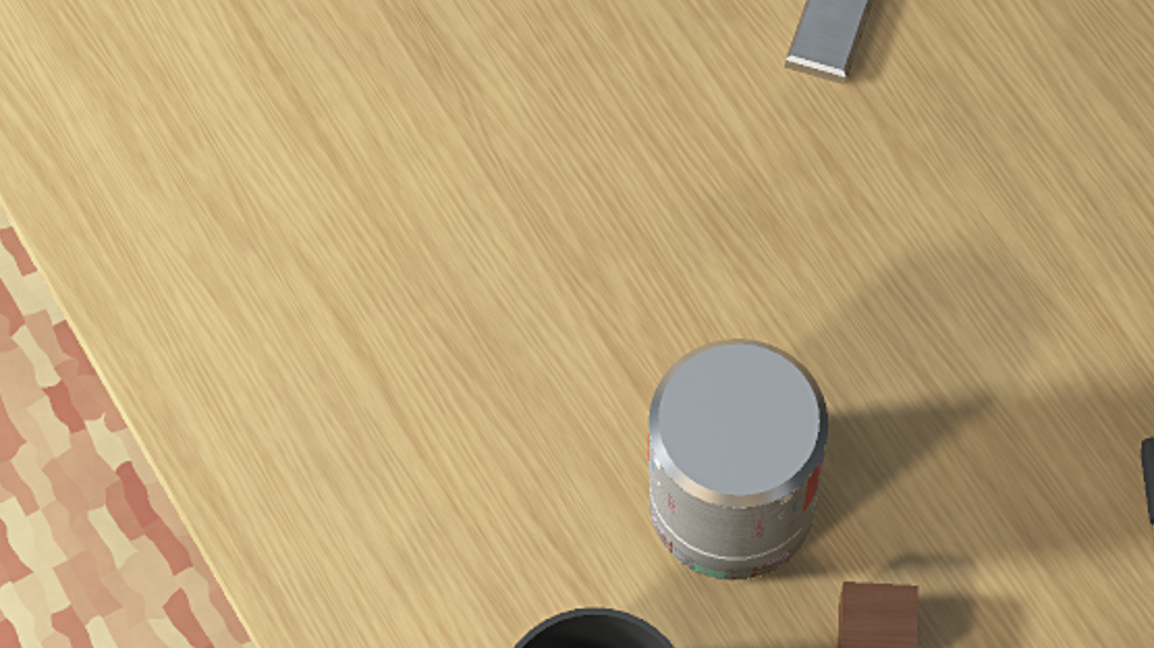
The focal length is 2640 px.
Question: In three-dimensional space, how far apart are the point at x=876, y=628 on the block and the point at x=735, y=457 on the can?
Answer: 11.3 cm.

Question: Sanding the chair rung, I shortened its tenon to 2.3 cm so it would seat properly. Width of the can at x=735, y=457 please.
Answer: 7 cm.

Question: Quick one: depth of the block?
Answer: 112.8 cm.

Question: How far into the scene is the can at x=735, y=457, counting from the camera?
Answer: 107.3 cm.

